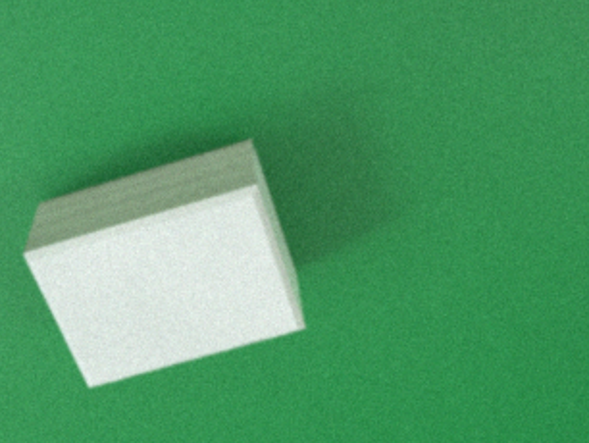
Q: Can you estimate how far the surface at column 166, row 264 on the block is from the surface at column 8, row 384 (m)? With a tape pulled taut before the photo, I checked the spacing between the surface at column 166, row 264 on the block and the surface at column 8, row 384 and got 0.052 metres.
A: 0.052 metres
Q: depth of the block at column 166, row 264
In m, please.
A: 0.145 metres
